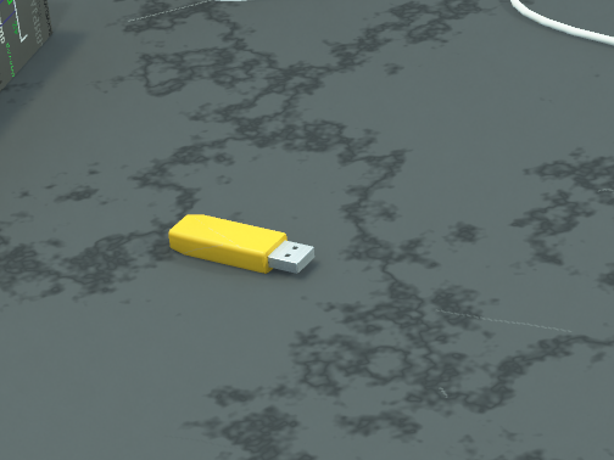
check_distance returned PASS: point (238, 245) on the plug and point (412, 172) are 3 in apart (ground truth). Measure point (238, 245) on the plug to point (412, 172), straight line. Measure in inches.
3
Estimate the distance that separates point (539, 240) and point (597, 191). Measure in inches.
1.3
